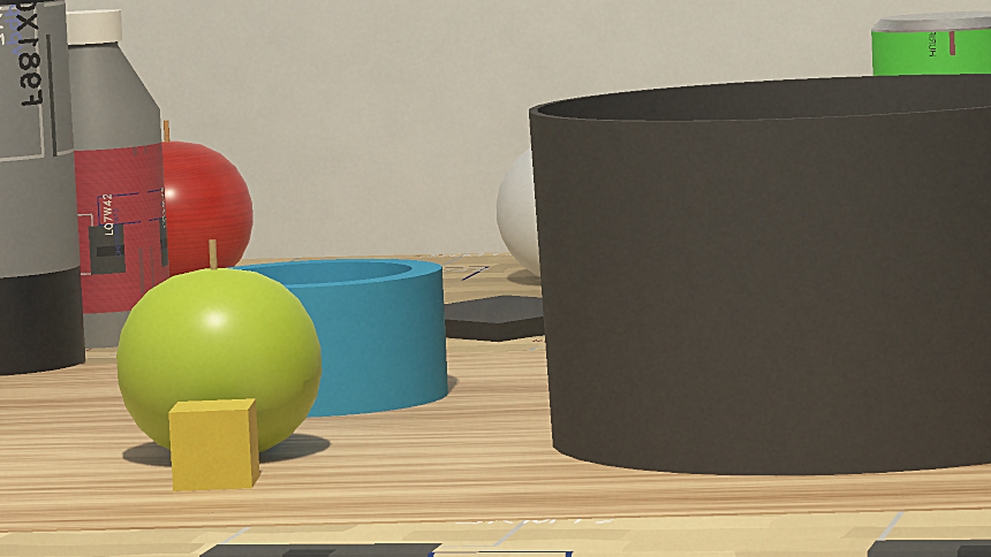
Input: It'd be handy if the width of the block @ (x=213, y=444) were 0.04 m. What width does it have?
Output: 0.03 m
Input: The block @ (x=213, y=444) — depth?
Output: 1.43 m
